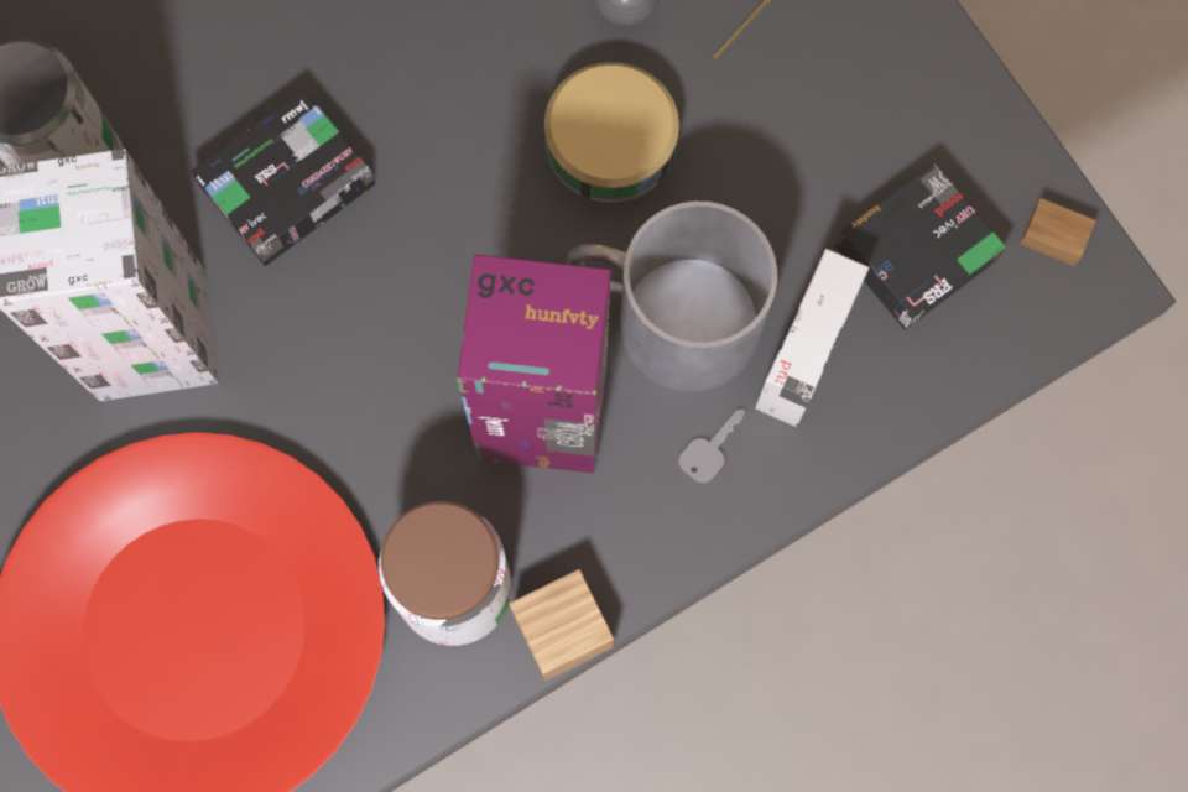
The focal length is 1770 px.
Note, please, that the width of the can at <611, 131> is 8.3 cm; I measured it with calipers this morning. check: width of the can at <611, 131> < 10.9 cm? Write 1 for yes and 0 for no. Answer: 1
